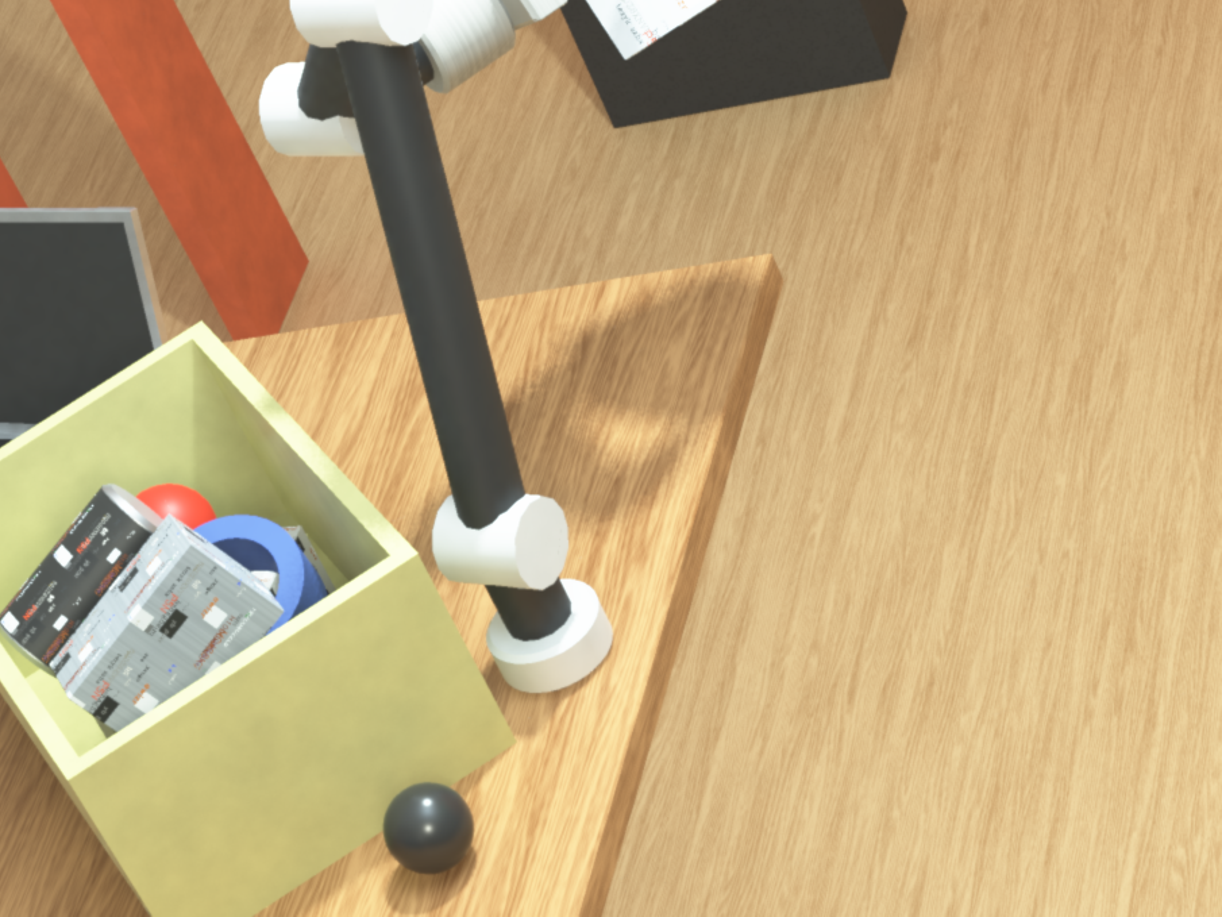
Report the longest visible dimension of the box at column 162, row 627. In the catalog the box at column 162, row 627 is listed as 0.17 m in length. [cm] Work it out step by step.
Real span = 17.0 cm (from the question)
There's nothing to calculate: the length is 17.0 cm.
